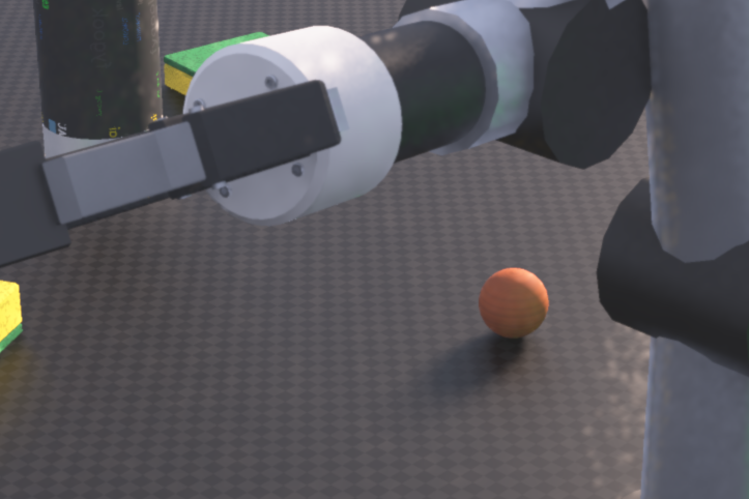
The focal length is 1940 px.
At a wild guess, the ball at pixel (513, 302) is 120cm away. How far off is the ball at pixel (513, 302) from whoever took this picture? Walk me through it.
True size ≈ 4.1 cm
Edge pixels: (479, 303), (547, 303)
Apparent size = 547 − 479 = 68 px
Depth = focal length × true size ÷ apparent size = 1940 × 4.1 ÷ 68 = 117.0 cm
